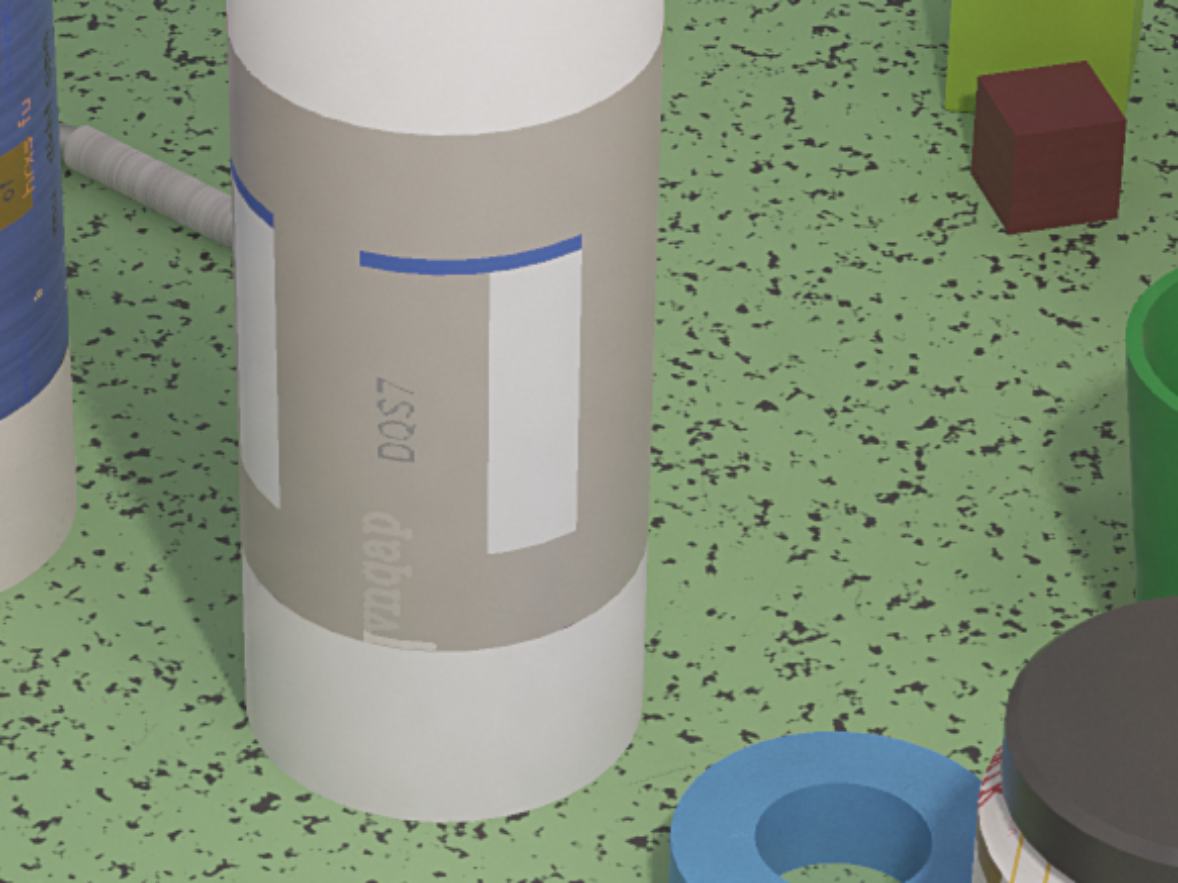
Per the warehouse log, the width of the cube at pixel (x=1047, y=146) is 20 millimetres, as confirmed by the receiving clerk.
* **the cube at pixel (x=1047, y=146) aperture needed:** 20 millimetres.
